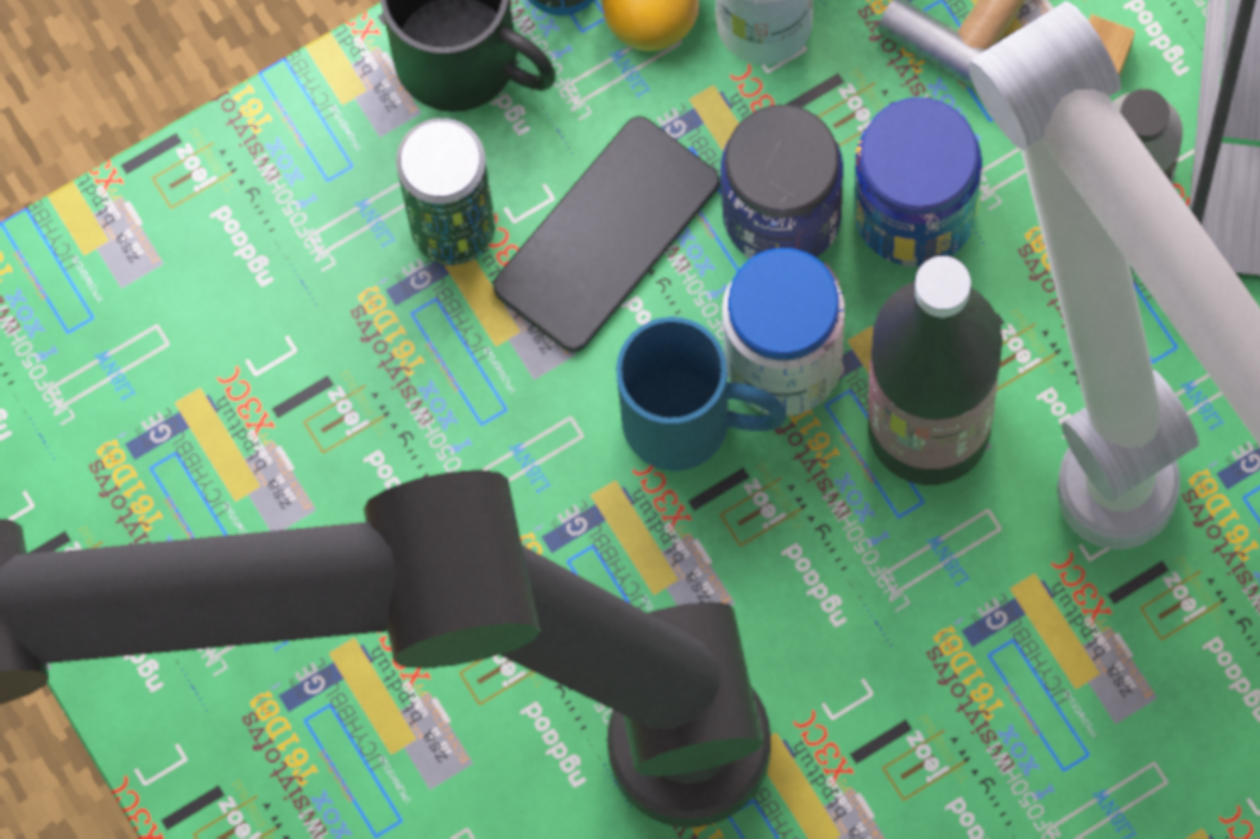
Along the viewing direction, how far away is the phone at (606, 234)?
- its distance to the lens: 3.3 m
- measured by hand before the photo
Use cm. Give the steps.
Distance = 330.0 cm (given)
No estimate is needed, so the answer is 330.0 cm.
